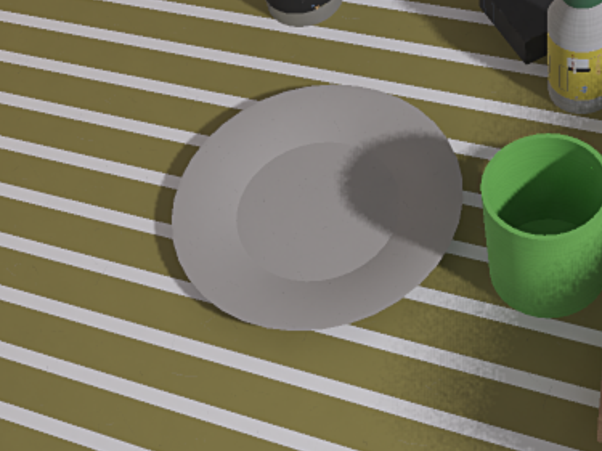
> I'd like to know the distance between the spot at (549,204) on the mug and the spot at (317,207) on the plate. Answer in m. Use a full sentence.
A straight line from the spot at (549,204) on the mug to the spot at (317,207) on the plate would be 0.162 m long.
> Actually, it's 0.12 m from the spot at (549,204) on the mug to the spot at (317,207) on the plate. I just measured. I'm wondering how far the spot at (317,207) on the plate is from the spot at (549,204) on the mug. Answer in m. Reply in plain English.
Straight-line distance, the spot at (549,204) on the mug to the spot at (317,207) on the plate: 0.12 m.
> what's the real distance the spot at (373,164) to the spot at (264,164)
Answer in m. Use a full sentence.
The spot at (373,164) and the spot at (264,164) are 0.06 m apart.
